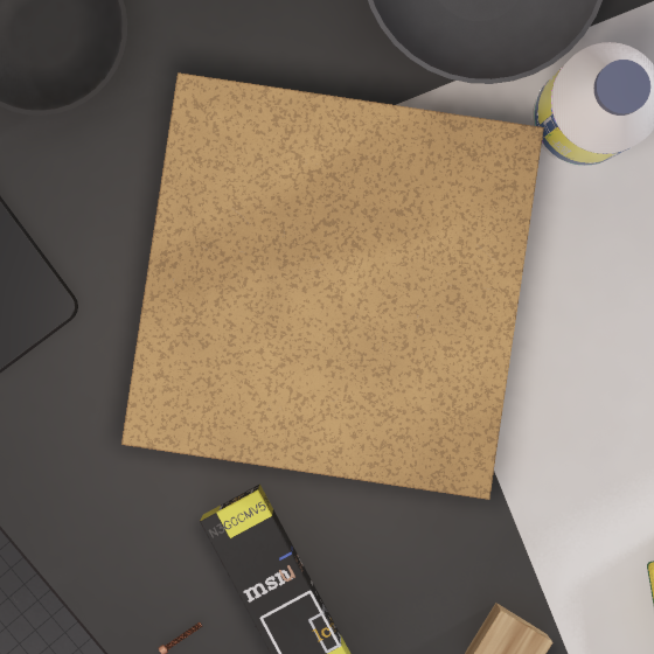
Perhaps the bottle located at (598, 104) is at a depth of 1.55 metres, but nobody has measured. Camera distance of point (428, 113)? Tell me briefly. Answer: In camera coordinates, point (428, 113) has a depth of 1.36 metres.
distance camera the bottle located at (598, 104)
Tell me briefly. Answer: In camera coordinates, the bottle located at (598, 104) has a depth of 1.26 metres.
